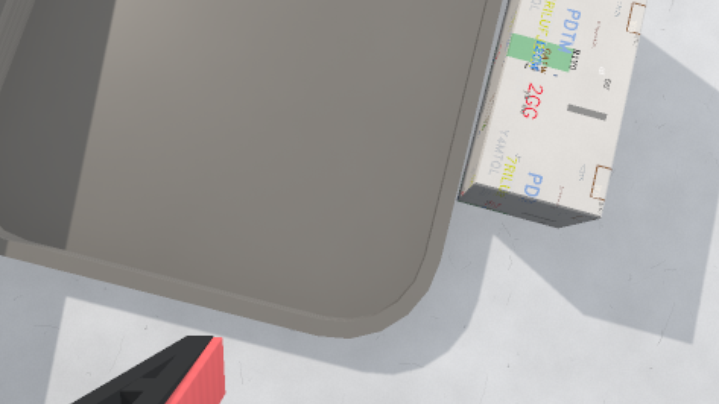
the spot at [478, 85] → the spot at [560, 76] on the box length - 49mm
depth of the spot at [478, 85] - 259mm
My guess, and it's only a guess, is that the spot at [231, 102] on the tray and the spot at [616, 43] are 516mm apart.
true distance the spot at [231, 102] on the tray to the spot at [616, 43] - 182mm
